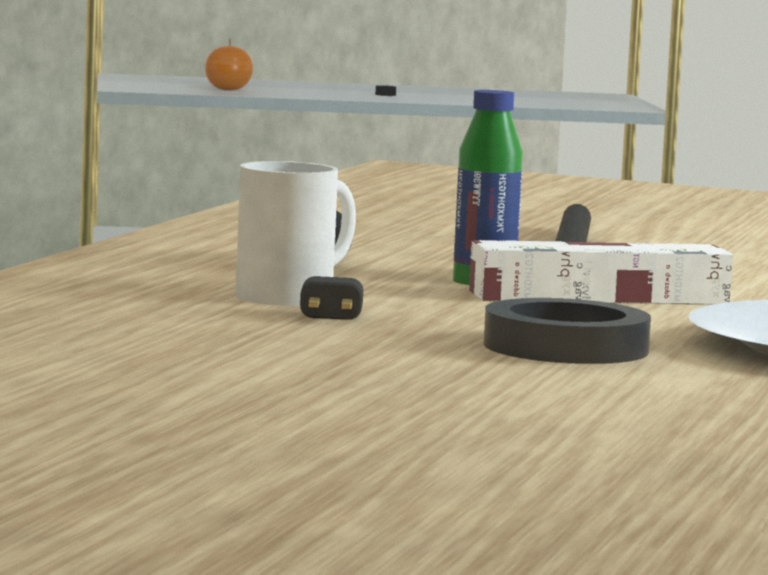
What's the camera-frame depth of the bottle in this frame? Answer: 192 cm
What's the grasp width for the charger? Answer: 3 cm
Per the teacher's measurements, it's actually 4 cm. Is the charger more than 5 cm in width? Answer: No
